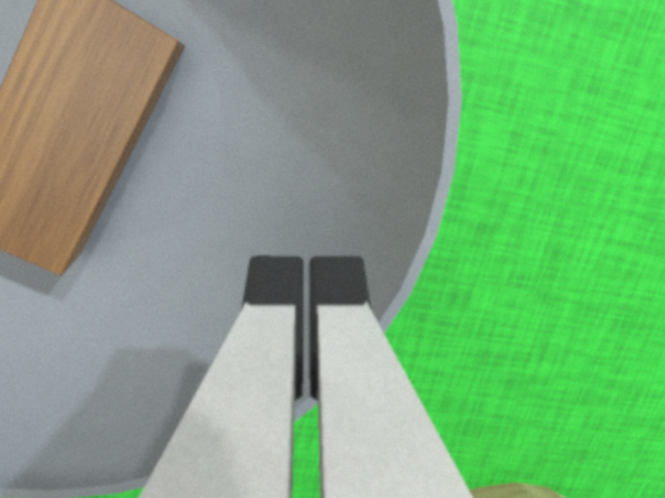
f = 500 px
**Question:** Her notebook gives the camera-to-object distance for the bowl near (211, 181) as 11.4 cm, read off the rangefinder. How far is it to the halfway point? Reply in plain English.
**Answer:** It works out to 5.7 cm.

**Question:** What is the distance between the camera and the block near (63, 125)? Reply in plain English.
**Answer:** Relative to the camera, the block near (63, 125) sits at a depth of 9.1 cm.

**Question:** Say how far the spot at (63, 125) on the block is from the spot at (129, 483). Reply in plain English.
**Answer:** Between the spot at (63, 125) on the block and the spot at (129, 483), the distance is 6.8 cm.

